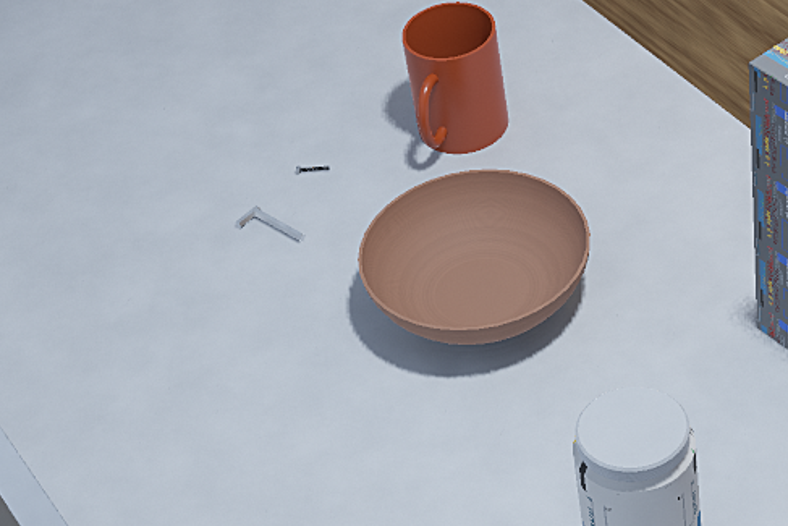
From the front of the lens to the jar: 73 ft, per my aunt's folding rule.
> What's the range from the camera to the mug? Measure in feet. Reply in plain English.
Maybe 6.1 ft.
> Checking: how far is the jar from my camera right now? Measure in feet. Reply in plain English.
That 73 ft doesn't fit this picture. I'd estimate 4.7 ft.
